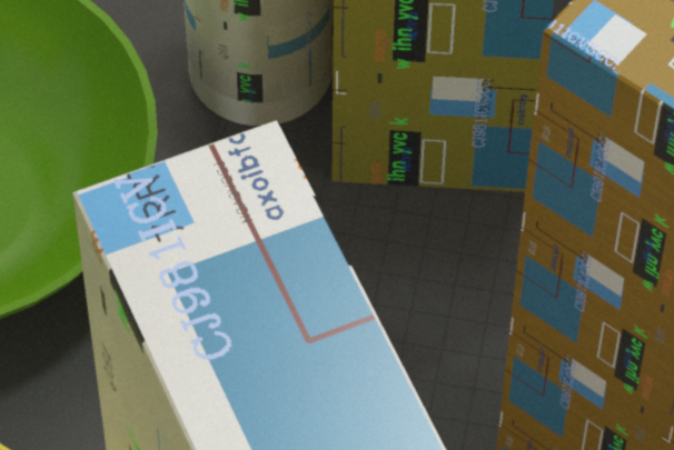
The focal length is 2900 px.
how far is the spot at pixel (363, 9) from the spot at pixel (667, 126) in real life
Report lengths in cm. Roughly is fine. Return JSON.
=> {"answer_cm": 26}
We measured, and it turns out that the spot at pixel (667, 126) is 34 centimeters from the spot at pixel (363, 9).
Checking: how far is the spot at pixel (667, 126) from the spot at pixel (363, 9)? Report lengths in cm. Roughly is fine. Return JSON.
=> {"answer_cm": 34}
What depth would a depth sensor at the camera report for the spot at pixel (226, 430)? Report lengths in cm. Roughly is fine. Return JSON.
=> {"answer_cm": 88}
